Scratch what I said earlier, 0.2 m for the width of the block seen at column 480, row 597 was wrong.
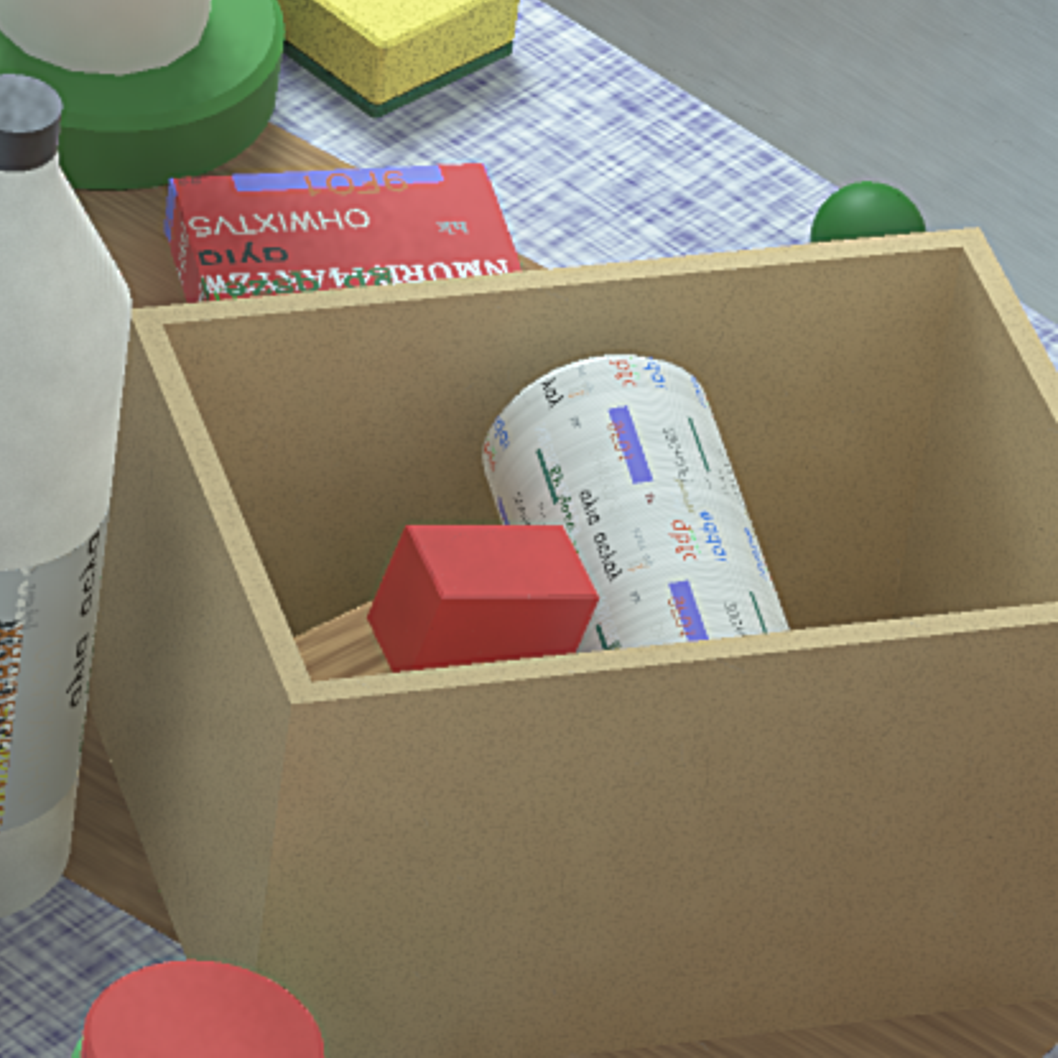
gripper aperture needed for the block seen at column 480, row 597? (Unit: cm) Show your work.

Distance ≈ 279.9 cm
Opposite edges: (475, 527), (488, 661)
Apparent size = √((488 - 475)² + (661 - 527)²) = 135 px
Focal length ≈ 8650 px
True size = distance × apparent size / focal length = 279.9 × 135 / 8650 = 4.4 cm
